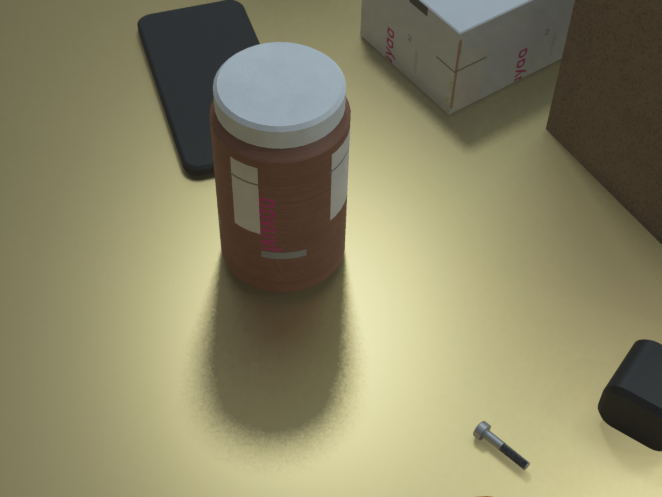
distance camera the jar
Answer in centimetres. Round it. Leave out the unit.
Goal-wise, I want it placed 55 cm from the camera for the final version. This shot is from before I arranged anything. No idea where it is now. 54
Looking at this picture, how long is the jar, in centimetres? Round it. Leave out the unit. 14
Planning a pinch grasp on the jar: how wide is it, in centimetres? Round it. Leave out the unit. 7
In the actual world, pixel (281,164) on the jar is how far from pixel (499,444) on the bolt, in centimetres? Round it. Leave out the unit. 18
